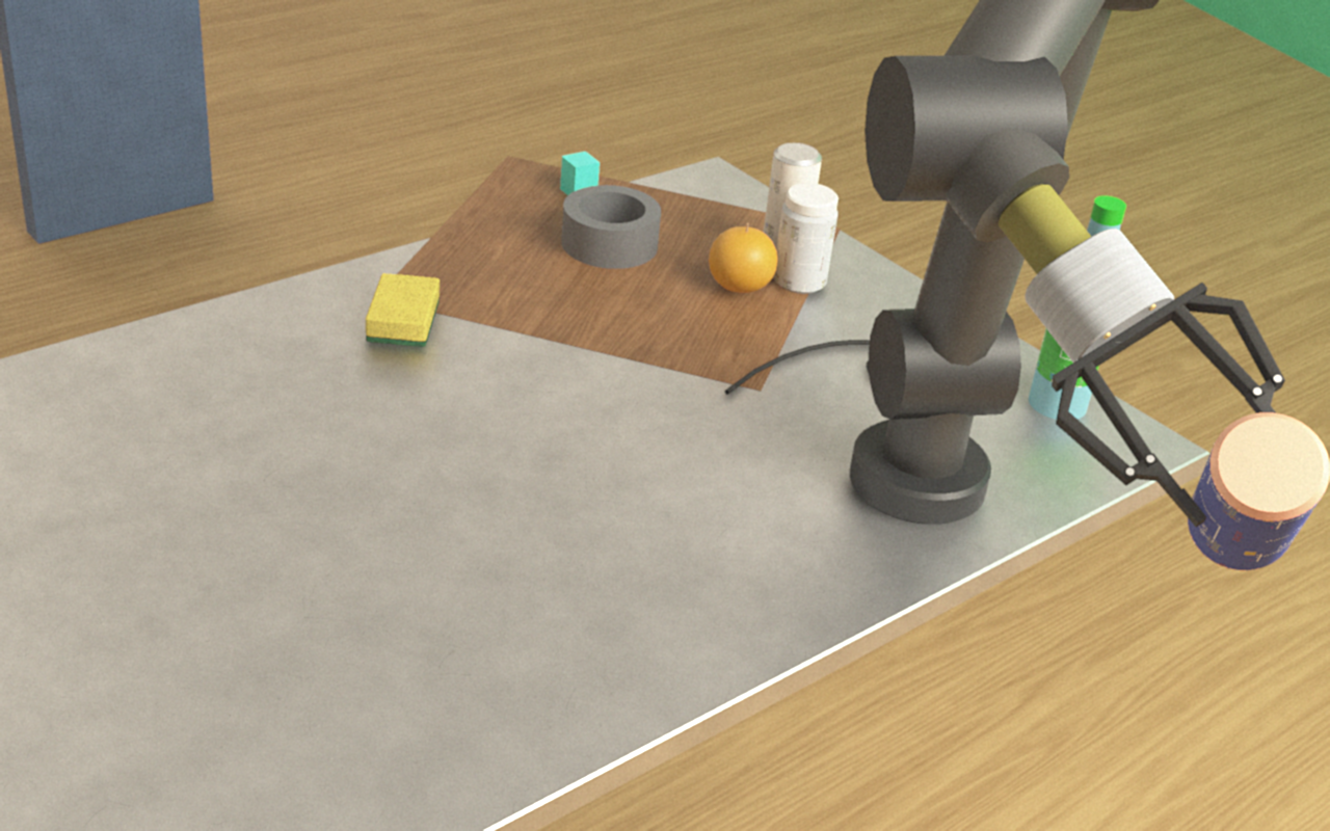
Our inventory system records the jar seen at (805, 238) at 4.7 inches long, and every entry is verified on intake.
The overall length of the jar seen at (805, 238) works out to 4.7 inches.
